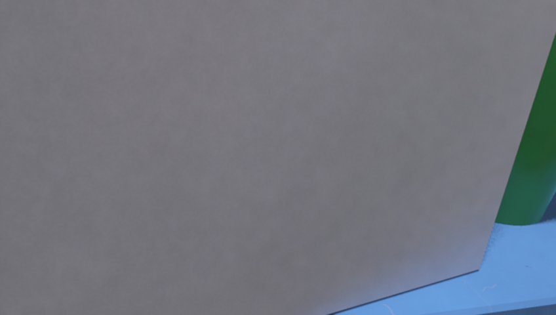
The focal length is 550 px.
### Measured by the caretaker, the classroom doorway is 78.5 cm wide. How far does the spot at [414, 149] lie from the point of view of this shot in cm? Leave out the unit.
19.2

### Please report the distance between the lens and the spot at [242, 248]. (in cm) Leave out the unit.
16.6

